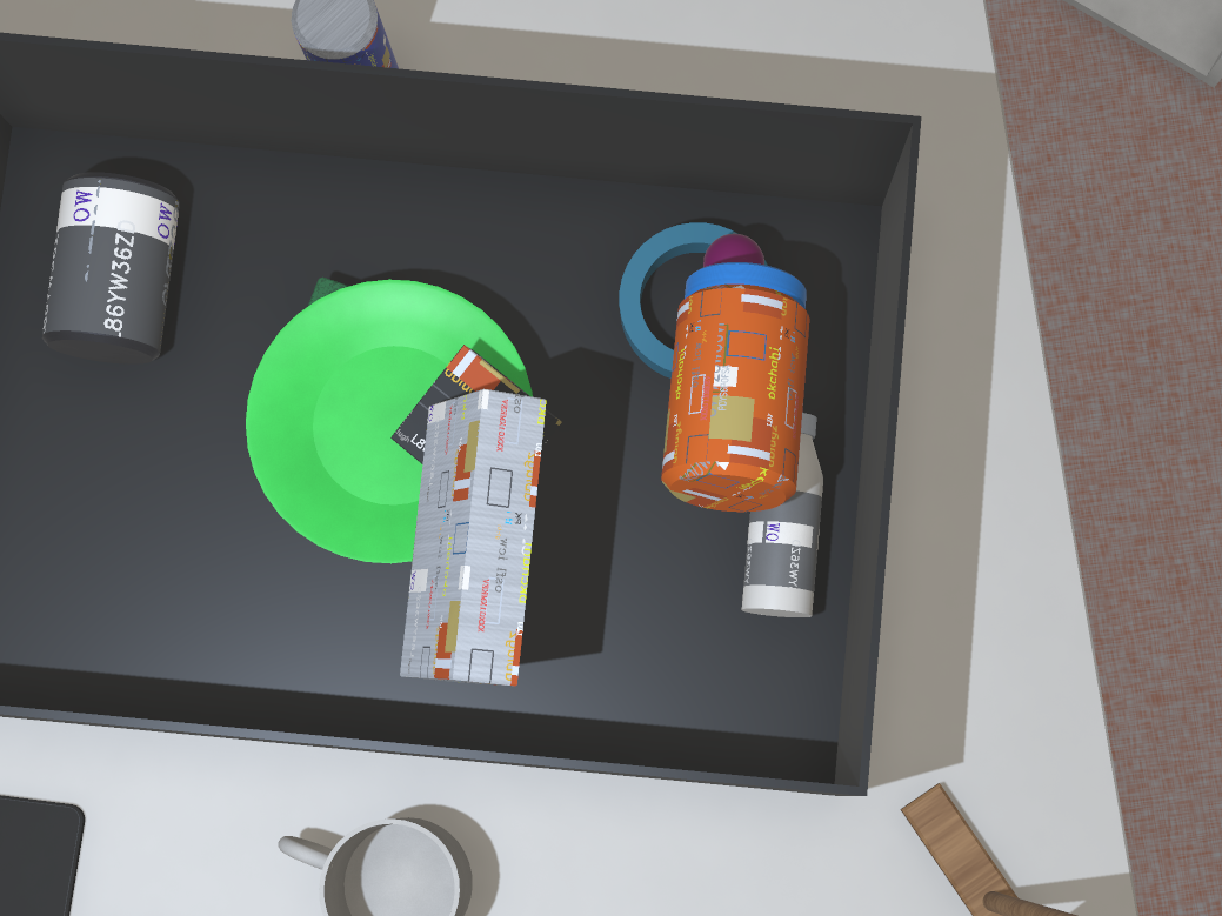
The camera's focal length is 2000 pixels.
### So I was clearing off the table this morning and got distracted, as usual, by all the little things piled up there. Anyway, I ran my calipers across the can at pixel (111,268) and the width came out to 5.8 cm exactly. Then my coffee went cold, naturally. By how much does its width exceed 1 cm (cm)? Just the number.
4.8

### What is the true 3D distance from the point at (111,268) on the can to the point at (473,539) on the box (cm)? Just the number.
25.9

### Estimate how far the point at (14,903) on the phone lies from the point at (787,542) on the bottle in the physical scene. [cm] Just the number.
43.7

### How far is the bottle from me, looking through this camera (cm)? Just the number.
101.8

